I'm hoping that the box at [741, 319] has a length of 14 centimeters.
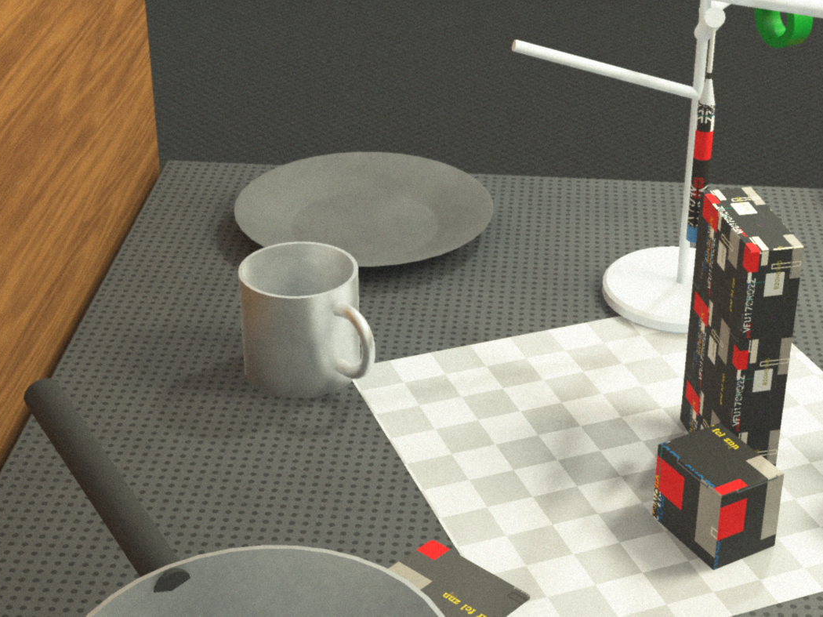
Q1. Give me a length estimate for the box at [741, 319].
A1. Looks like 16.3 centimeters.

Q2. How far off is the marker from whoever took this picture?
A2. Estimated at 114.5 centimeters.

